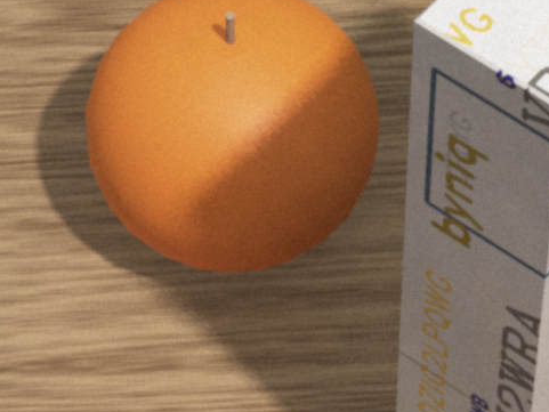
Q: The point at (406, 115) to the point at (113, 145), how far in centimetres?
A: 10.5 cm
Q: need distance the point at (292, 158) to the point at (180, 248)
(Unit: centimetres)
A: 4 cm
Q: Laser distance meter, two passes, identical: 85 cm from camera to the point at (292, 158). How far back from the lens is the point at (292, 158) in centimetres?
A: 85 cm
